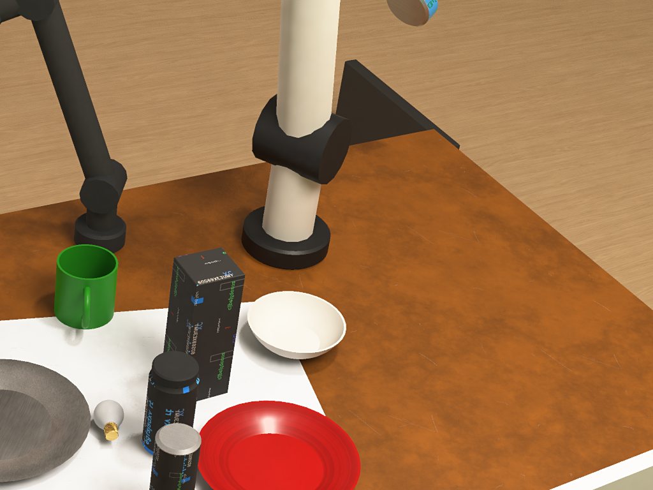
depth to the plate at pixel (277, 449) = 1.78 m
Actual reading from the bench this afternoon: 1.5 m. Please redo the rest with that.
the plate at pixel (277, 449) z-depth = 1.5 m
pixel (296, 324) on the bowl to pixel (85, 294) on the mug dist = 0.27 m
